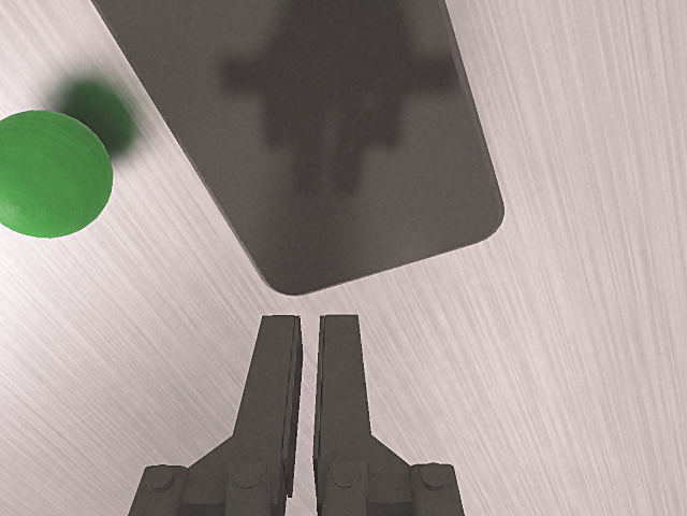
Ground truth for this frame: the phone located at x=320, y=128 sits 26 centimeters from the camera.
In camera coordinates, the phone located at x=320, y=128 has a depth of 26 centimeters.
